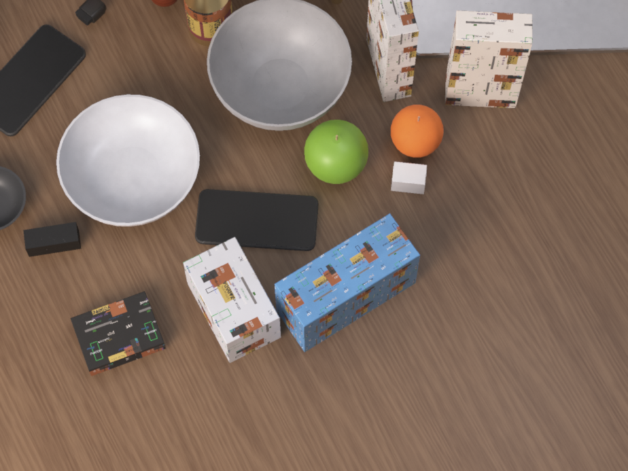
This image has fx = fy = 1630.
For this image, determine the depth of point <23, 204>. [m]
2.04
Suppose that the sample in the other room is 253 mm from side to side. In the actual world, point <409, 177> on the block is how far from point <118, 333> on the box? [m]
0.41
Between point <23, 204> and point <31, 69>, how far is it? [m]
0.2
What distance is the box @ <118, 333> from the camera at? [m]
1.97
